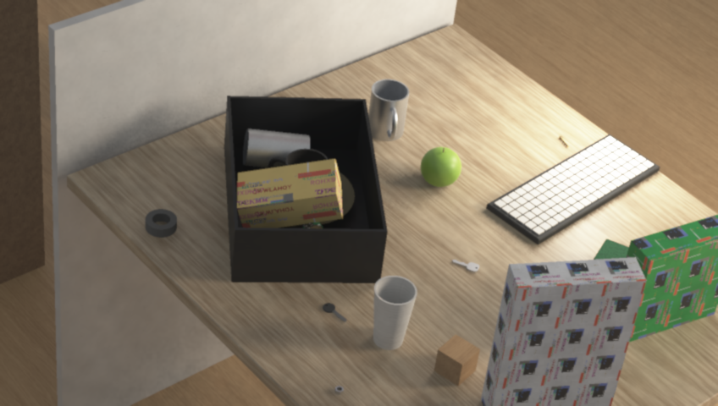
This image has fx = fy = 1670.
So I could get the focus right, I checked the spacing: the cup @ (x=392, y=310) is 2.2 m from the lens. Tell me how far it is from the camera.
2.2 m, going by the figure you gave.

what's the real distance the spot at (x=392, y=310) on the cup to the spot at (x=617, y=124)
1.62 m

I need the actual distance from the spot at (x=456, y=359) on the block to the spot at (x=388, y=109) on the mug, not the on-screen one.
Straight line: 0.52 m.

